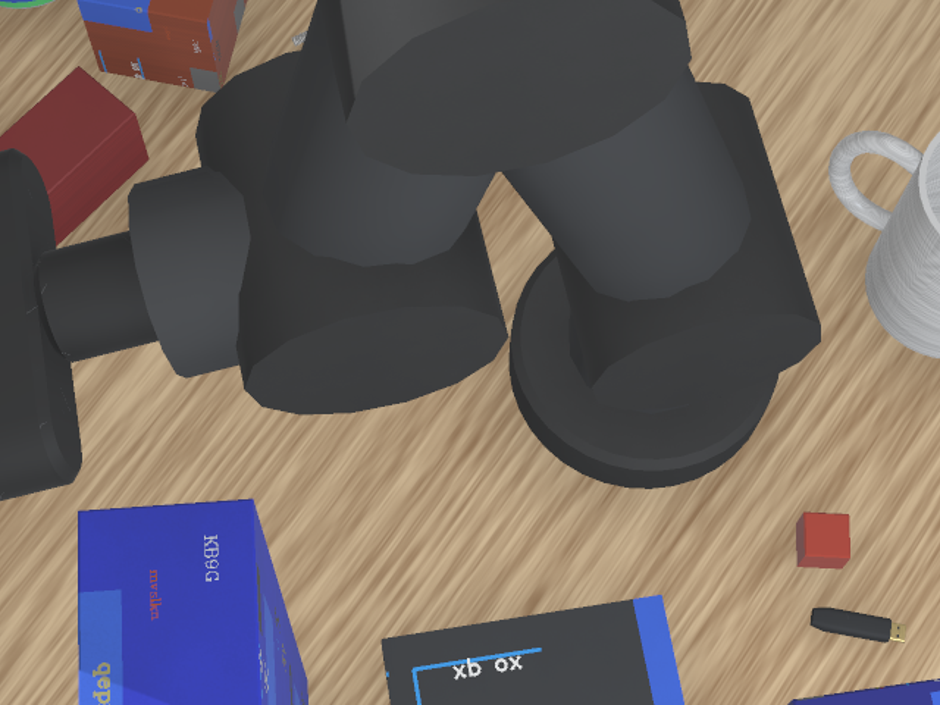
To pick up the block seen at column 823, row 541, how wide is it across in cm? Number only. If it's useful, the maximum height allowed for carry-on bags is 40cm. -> 2.3
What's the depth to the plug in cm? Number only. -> 82.2
